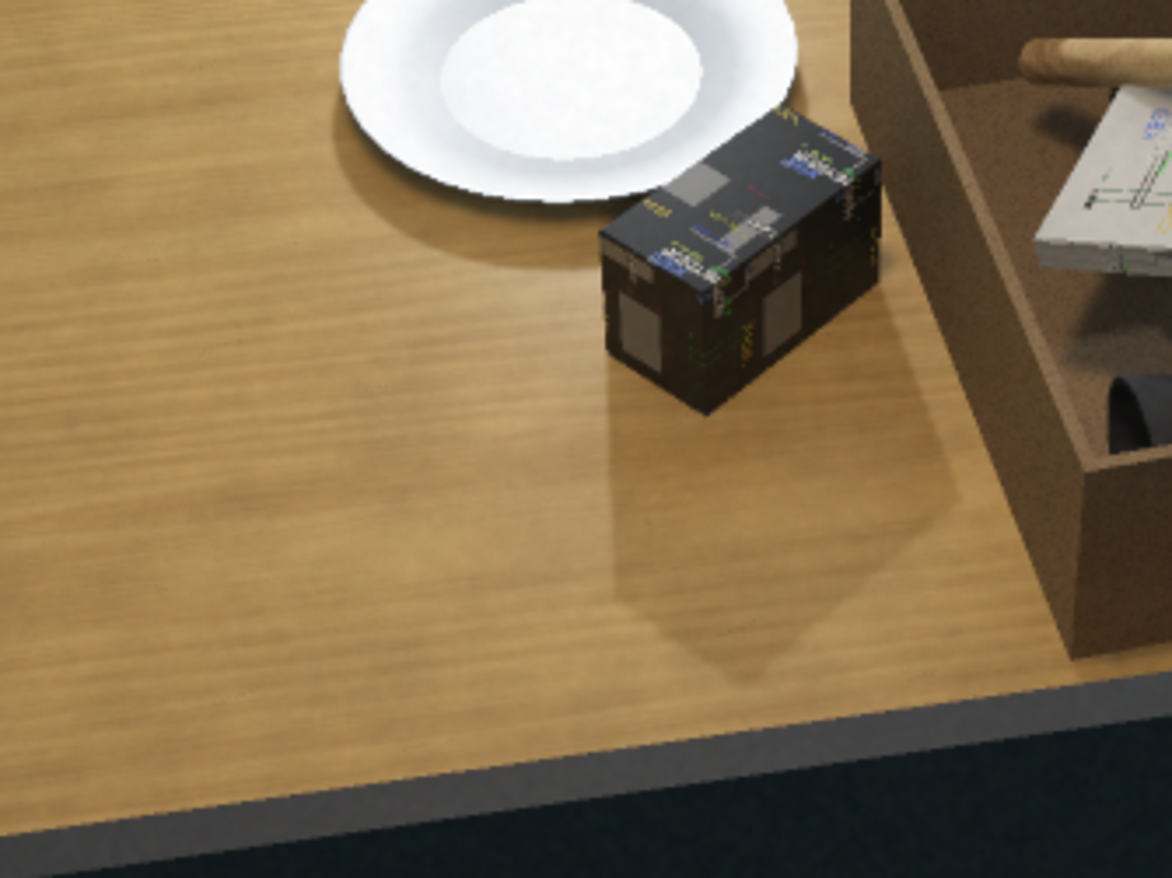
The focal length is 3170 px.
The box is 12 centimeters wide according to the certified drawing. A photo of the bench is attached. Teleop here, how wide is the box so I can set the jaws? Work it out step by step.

Actual span ≈ 12.0 cm (from the question)
So the width is 12.0 cm.
